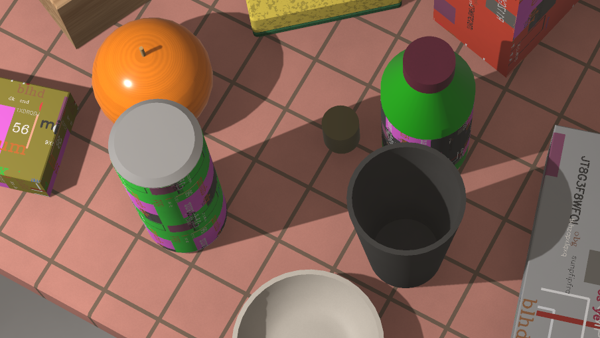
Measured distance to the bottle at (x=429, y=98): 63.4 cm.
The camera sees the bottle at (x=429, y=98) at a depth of 63.4 cm.
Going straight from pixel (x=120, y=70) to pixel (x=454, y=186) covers 16.4 cm.
